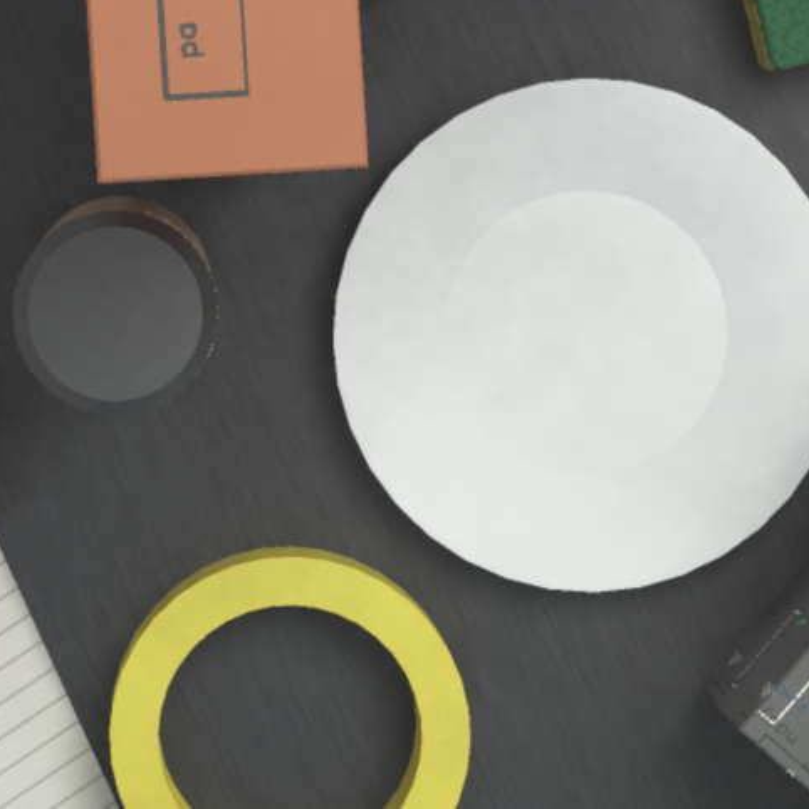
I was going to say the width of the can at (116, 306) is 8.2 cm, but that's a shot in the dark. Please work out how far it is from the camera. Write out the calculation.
True size: about 5.4 cm
Edges: (42, 383), (192, 233)
Apparent size = sqrt((192 - 42)^2 + (383 - 233)^2) = 212 px
Focal length: about 3710 px
Depth = focal length * true size / apparent size = 3710 * 5.4 / 212 = 94.5 cm
